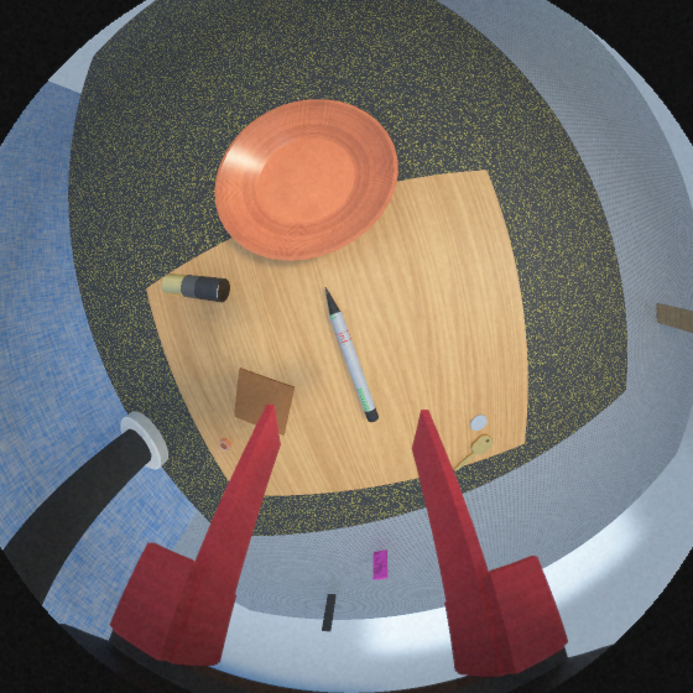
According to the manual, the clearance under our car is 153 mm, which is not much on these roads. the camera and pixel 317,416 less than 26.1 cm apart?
yes

